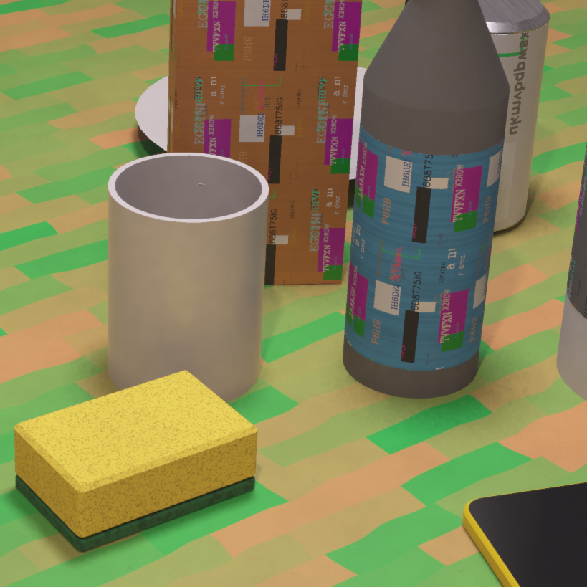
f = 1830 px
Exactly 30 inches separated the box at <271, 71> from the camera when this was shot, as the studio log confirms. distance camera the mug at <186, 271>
The camera is 27.2 inches from the mug at <186, 271>.
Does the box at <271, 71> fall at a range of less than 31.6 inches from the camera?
yes
